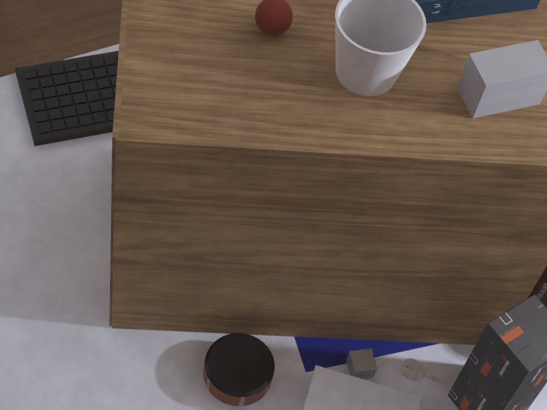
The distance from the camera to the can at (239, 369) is 1.51 m.
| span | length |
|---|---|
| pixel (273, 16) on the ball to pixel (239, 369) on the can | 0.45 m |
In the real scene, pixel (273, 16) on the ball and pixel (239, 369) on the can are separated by 0.45 m, point to point.
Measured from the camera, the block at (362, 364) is 1.54 m away.
